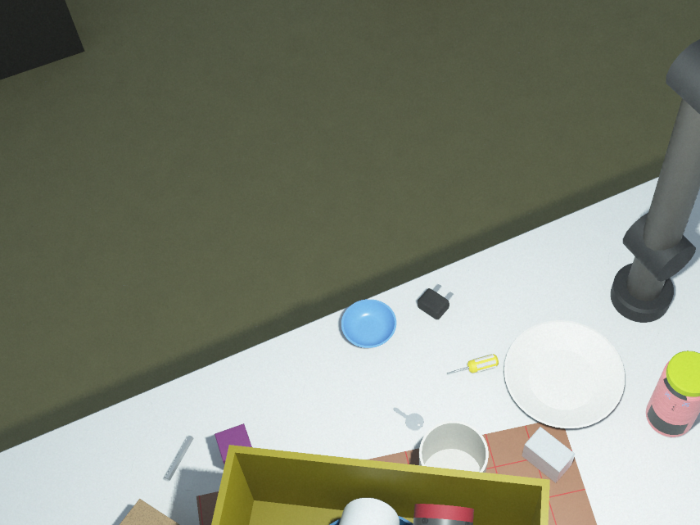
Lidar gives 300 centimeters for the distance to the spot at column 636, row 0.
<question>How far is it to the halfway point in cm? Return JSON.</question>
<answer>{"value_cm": 150}</answer>
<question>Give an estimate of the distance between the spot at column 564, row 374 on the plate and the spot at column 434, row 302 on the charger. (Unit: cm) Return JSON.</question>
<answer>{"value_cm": 23}</answer>
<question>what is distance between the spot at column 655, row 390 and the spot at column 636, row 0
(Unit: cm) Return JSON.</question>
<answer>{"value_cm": 189}</answer>
